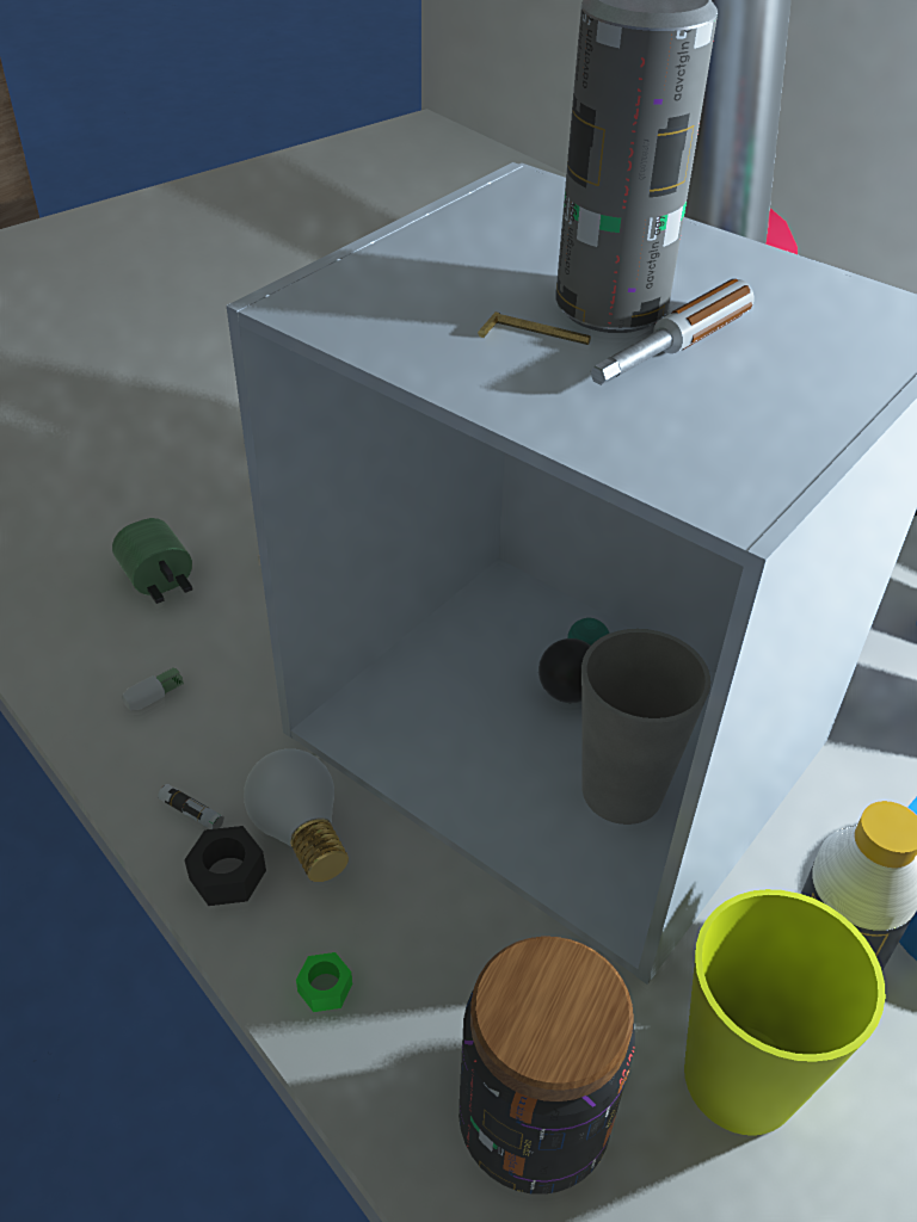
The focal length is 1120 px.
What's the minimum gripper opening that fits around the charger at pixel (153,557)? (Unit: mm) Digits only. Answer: 44
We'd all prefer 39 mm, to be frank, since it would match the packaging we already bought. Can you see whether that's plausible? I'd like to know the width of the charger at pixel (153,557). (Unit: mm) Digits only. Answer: 44
